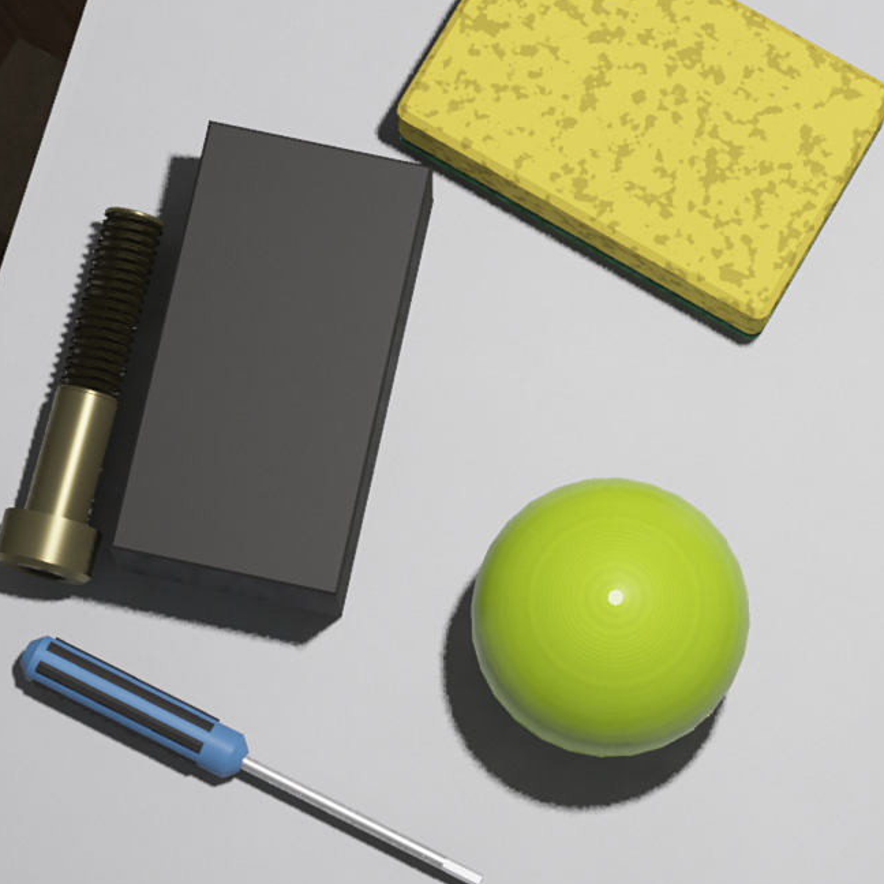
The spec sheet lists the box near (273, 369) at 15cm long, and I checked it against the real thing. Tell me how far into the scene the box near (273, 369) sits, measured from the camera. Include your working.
Real size = 15.0 cm (your figure)
Opposite edges: (223, 591), (322, 143)
Size in pixels = √((322 - 223)² + (591 - 143)²) = 459 px
Focal length ≈ 3940 px
Depth = focal length · real size / size in pixels = 3940 · 15.0 / 459 = 128.8 cm
